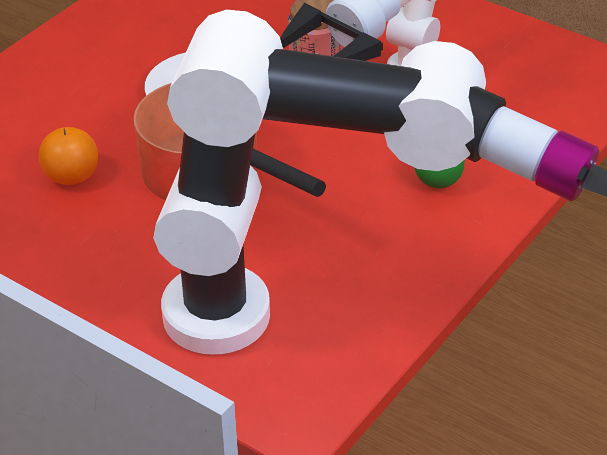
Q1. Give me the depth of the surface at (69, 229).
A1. 196 centimeters.

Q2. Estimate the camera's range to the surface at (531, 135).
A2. 160 centimeters.

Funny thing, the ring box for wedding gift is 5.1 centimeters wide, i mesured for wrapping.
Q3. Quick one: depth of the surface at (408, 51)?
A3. 214 centimeters.

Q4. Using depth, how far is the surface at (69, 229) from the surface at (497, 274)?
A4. 58 centimeters.

